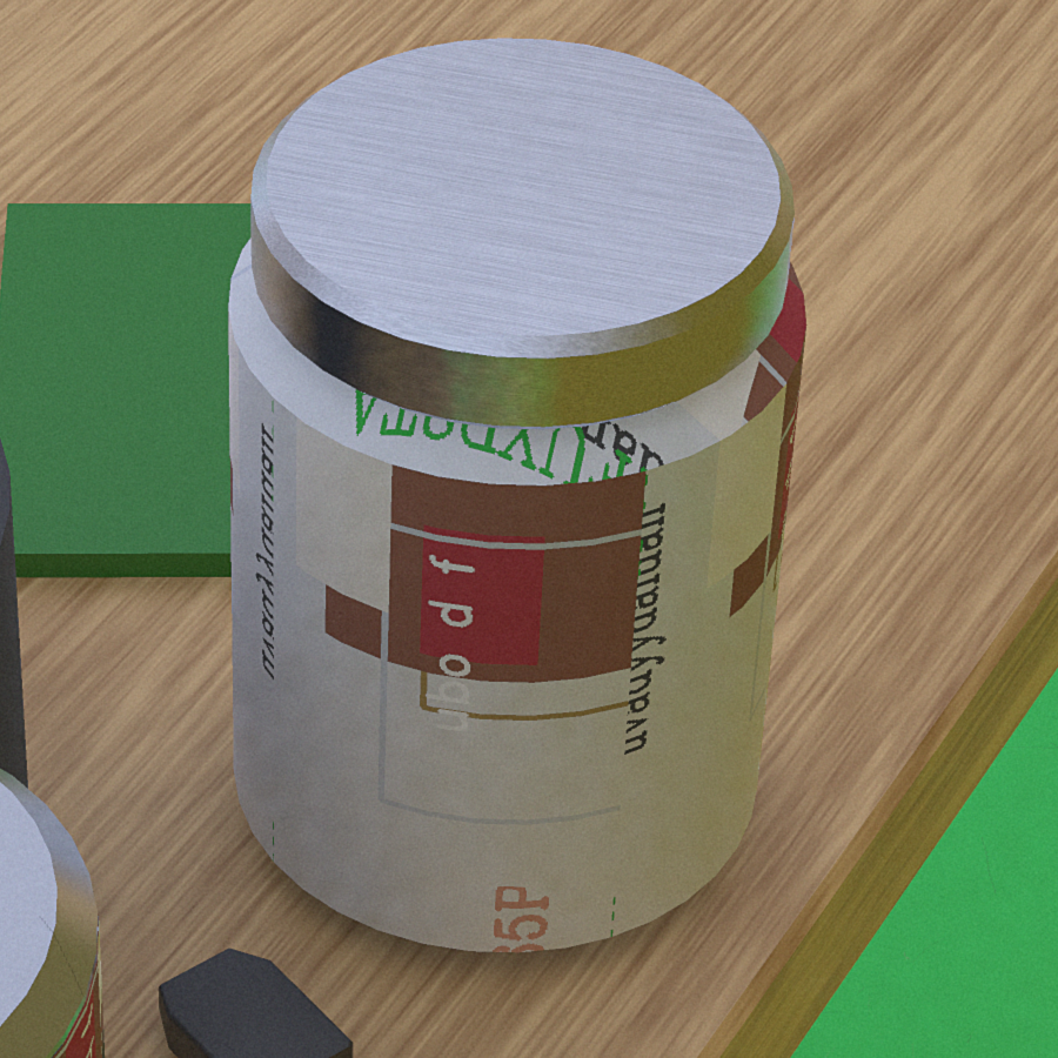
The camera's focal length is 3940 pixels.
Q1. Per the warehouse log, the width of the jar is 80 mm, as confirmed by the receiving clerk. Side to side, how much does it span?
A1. 80 mm.

